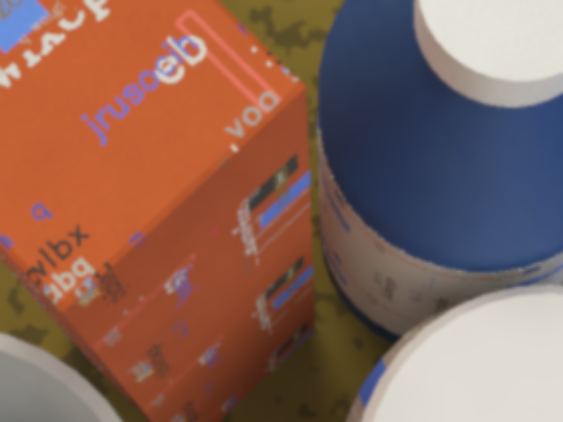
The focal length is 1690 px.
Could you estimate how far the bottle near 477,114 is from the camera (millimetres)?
269 millimetres.
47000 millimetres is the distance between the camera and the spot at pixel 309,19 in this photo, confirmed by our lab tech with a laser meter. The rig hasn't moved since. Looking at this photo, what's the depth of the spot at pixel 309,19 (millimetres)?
I think there's been a mix-up: it looks like 424 millimetres, not 47000 millimetres.
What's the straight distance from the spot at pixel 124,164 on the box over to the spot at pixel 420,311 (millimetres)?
Just about 145 millimetres.
